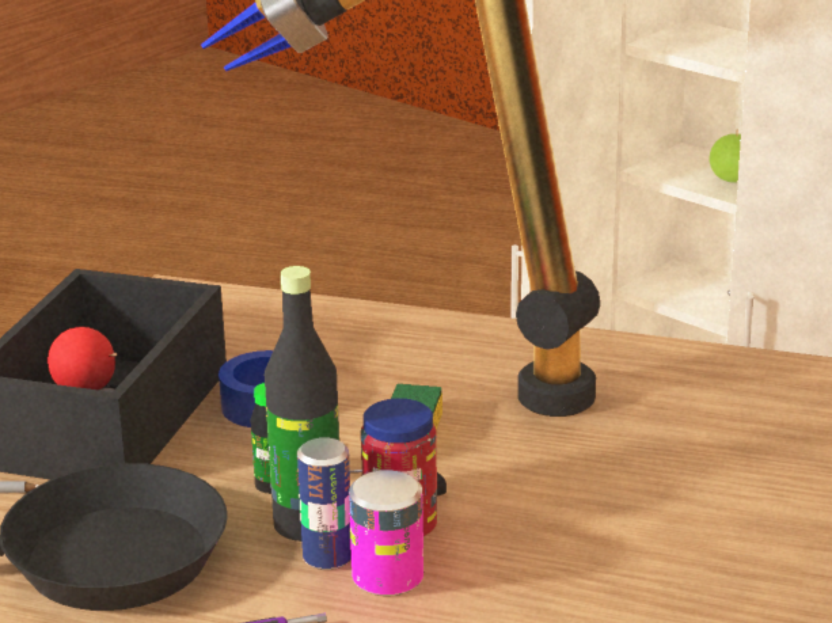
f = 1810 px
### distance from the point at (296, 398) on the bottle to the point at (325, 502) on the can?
Estimated: 0.11 m.

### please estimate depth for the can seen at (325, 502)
I'd estimate 1.85 m.

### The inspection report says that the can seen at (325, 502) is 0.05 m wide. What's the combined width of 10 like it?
That comes to 0.5 m.

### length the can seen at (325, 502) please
0.14 m end to end.

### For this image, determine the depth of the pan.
The camera is 2.01 m from the pan.

